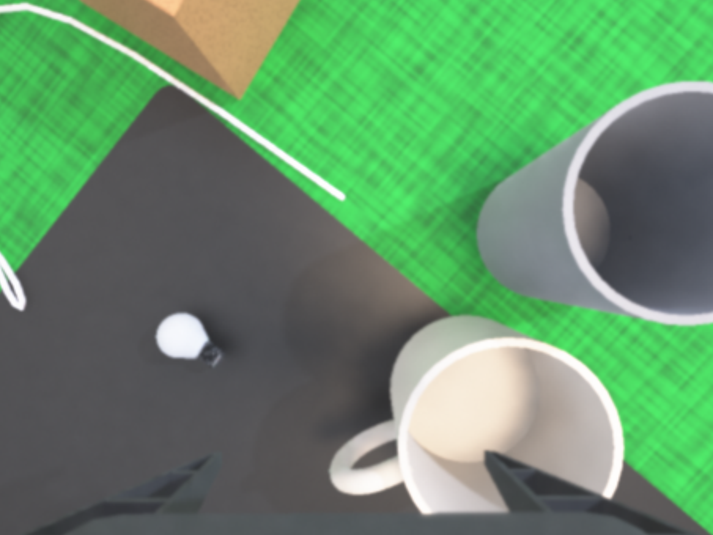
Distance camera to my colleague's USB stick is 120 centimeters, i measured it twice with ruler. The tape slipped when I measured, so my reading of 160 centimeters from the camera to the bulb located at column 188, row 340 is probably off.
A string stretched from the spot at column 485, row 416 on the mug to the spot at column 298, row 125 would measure 20 centimeters.
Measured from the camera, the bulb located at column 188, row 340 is 23 centimeters away.
